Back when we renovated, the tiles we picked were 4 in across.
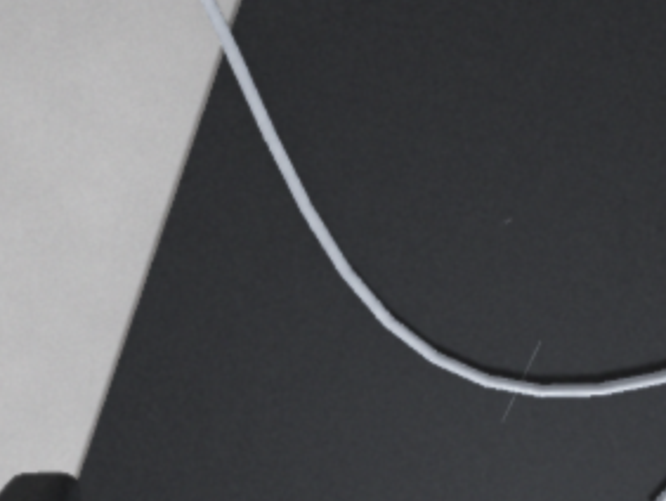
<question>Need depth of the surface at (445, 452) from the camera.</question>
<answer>14.2 in.</answer>
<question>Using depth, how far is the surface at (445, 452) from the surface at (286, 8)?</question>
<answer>6.5 in.</answer>
